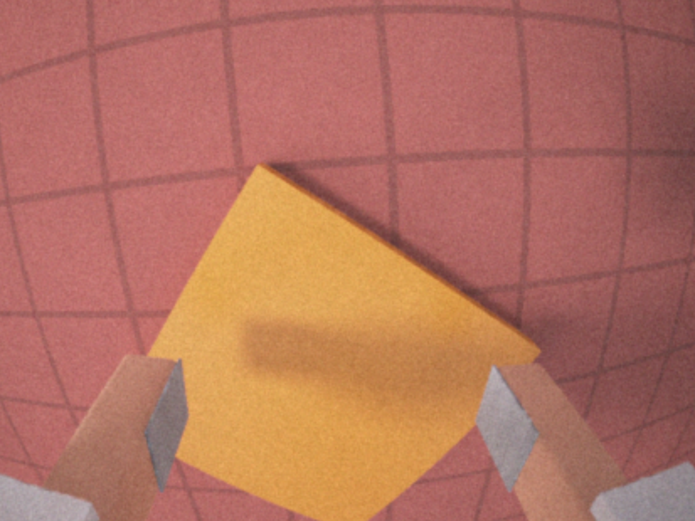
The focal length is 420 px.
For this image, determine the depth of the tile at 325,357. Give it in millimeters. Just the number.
114

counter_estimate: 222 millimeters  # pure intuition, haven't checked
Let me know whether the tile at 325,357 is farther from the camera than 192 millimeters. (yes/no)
No.

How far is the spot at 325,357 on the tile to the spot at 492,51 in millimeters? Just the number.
95

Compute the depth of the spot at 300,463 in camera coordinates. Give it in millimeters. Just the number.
127

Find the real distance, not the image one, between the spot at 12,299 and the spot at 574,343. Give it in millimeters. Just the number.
194

